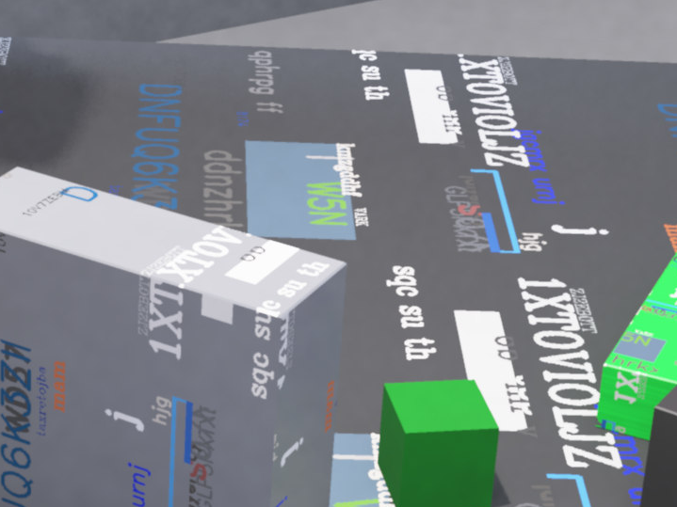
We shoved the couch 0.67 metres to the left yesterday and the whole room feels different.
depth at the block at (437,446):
1.057 metres
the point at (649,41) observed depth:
3.835 metres
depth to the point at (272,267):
0.87 metres
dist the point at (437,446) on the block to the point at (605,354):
0.205 metres
